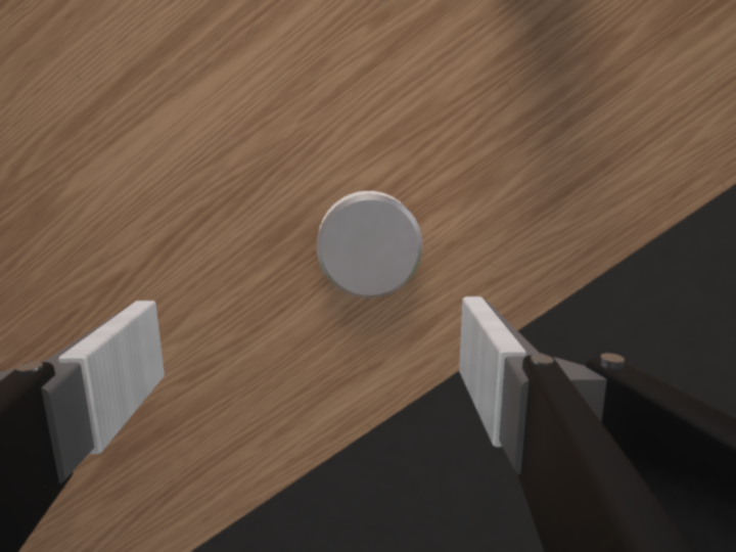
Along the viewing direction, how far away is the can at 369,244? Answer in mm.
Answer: Approx. 394 mm.
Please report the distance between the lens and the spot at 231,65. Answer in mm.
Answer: Approx. 388 mm.
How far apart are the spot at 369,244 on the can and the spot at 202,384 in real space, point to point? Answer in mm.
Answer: Approx. 205 mm.
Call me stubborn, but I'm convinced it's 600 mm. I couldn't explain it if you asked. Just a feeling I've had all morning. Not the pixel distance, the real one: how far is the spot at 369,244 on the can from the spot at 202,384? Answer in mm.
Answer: Approx. 205 mm.
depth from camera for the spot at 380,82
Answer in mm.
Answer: Approx. 397 mm.
